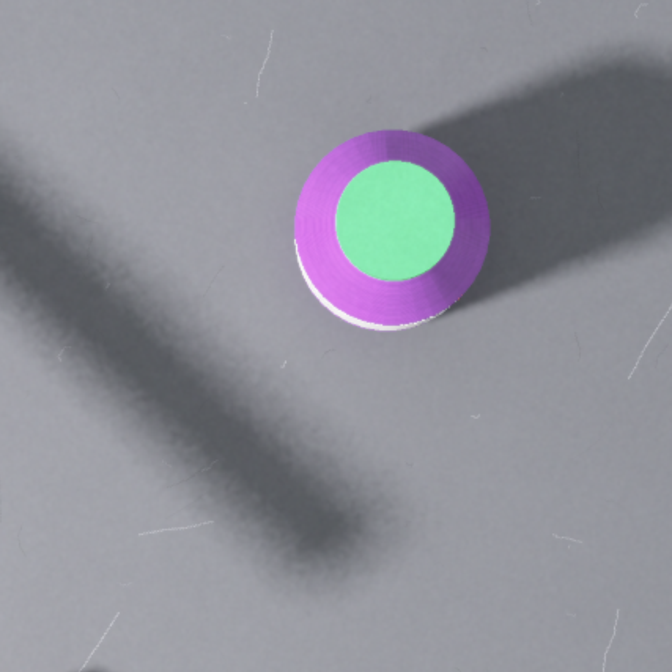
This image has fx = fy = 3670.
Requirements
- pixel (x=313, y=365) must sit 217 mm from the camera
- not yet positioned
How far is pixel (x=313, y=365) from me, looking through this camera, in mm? Around 1031 mm.
